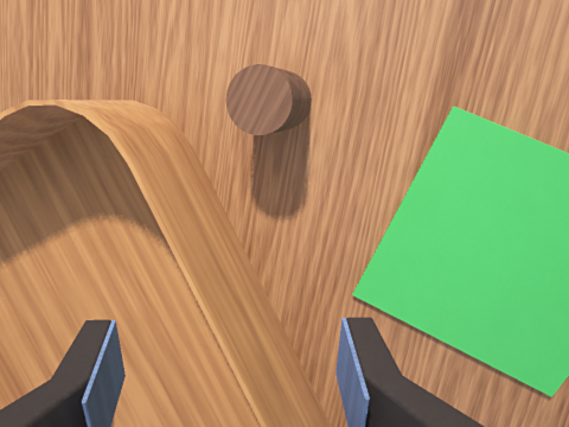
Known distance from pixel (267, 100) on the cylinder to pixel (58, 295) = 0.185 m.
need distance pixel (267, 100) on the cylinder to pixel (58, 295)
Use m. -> I'll go with the given 0.185 m.
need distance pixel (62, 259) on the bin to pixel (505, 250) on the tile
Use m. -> It comes to 0.233 m.
